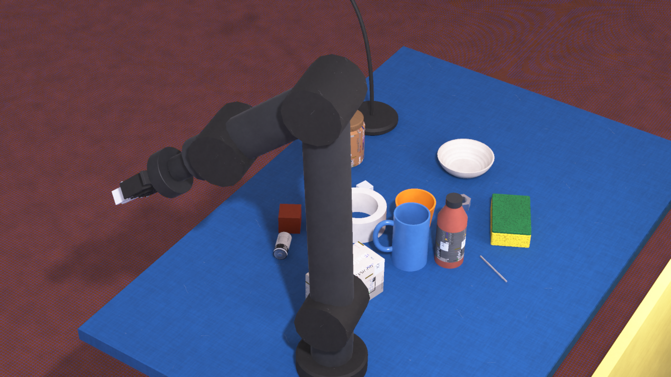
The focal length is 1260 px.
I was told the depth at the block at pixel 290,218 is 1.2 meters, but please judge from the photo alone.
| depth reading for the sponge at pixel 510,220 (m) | 2.4 |
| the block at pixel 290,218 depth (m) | 2.4 |
